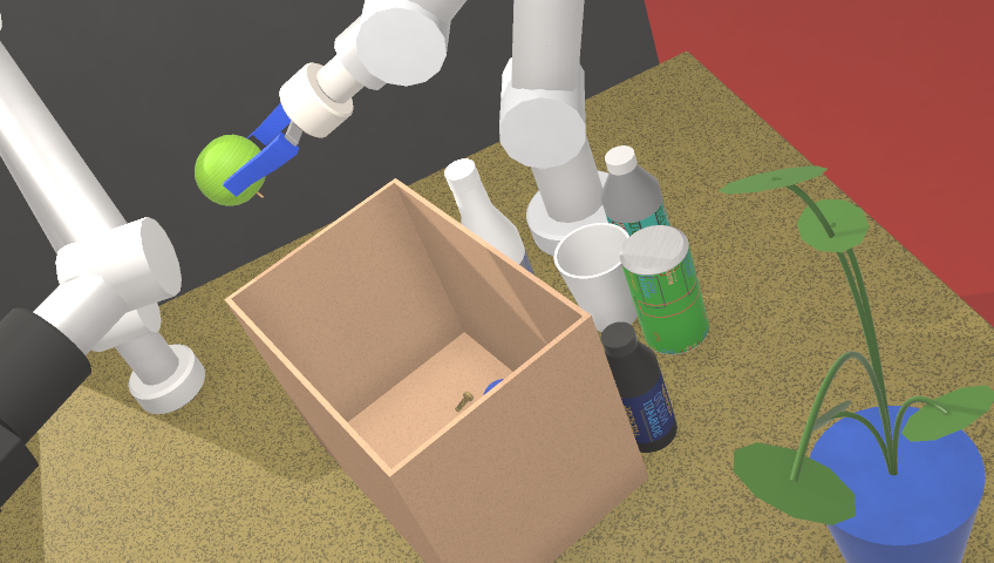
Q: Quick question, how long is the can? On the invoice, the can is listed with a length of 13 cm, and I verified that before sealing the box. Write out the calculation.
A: True size: about 13.0 cm (as stated)
Answer: 13.0 cm
